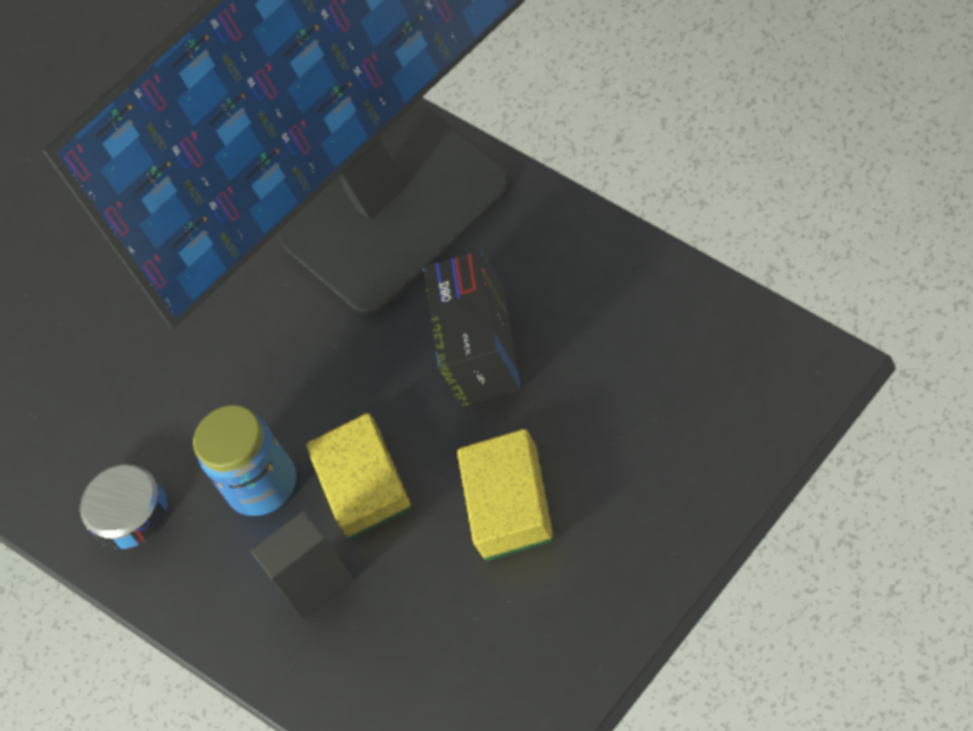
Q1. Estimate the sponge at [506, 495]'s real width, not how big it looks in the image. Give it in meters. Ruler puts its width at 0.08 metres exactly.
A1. 0.08 metres

